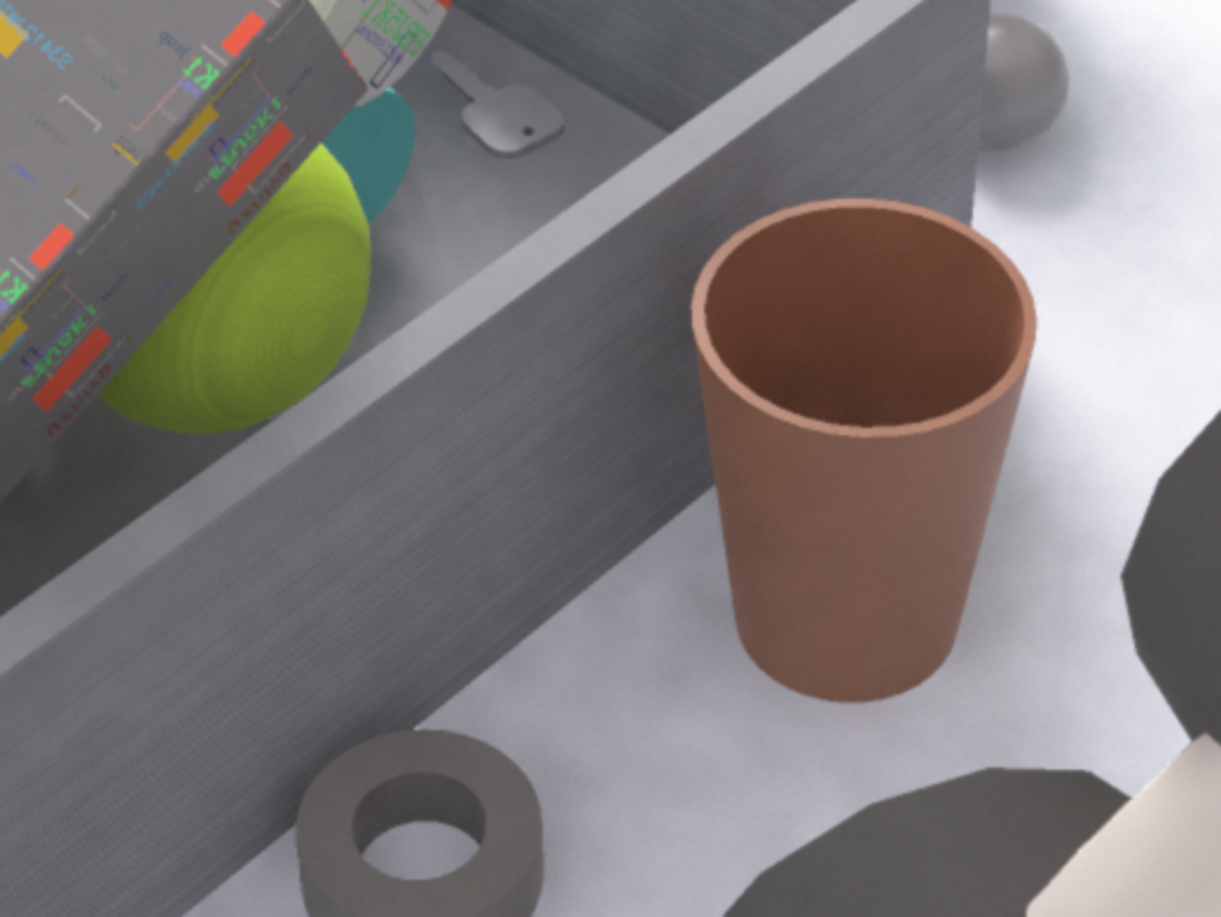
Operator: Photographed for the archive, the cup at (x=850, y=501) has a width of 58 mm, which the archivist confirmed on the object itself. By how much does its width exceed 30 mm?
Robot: Going by the figure you gave, it's 28 mm.
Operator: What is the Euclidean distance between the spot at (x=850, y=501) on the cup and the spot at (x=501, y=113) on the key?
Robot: It comes to 207 mm.
